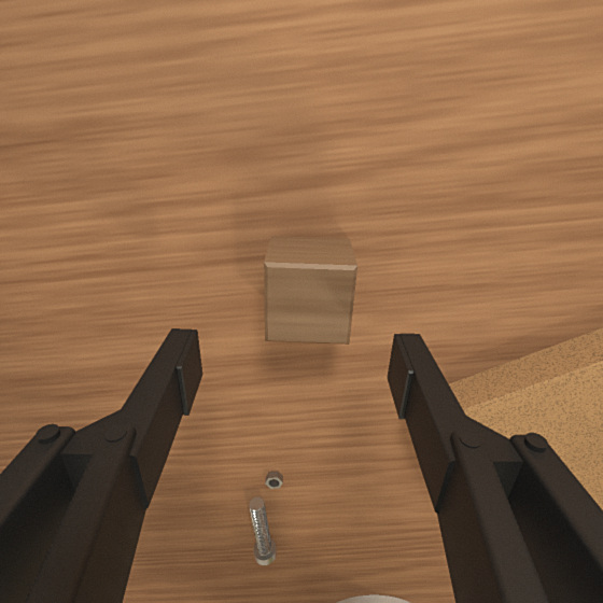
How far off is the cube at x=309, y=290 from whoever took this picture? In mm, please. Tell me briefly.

I'd estimate 151 mm.

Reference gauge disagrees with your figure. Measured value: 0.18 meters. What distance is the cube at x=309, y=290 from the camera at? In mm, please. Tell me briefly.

Based on your figure, 180 mm.

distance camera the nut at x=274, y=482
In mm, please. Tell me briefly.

295 mm.

